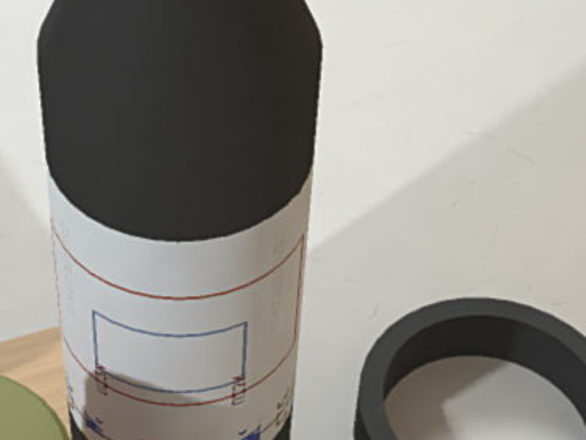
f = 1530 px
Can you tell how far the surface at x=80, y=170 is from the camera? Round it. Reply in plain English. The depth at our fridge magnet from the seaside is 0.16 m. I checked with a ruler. Looks like 0.4 m.
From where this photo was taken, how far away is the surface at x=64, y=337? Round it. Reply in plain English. The surface at x=64, y=337 sits about 0.47 m away.
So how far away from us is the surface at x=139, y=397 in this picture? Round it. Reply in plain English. Around 0.46 m.
